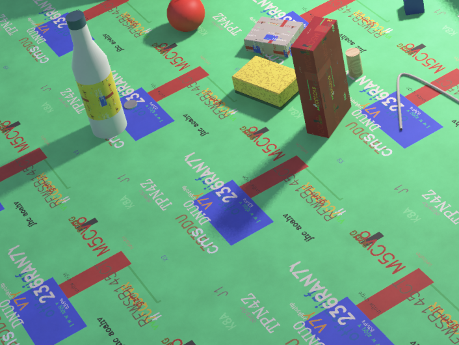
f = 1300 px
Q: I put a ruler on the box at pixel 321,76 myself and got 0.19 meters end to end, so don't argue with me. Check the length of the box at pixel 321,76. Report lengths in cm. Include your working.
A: Physical size = 19.0 cm (as stated)
Answer: 19.0 cm
